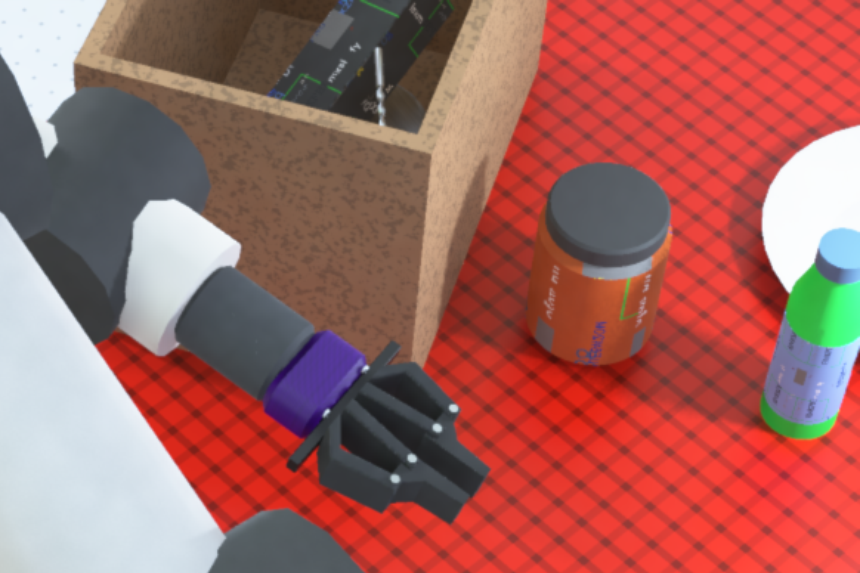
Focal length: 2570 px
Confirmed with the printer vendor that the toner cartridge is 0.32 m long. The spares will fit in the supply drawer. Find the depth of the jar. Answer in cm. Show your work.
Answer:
Physical size ≈ 7.5 cm
Edges: (534, 253), (662, 274)
Size in pixels = √((662 - 534)² + (274 - 253)²) = 130 px
Distance = focal length × physical size / size in pixels = 2570 × 7.5 / 130 = 148.3 cm
